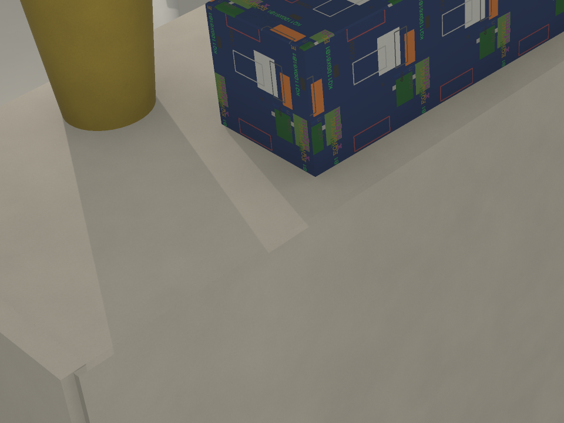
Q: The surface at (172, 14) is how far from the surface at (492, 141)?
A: 115 cm or so.
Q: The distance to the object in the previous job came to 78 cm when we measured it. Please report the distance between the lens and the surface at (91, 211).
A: I'd say 59 cm.
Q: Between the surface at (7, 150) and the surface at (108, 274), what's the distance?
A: It's about 12 cm.
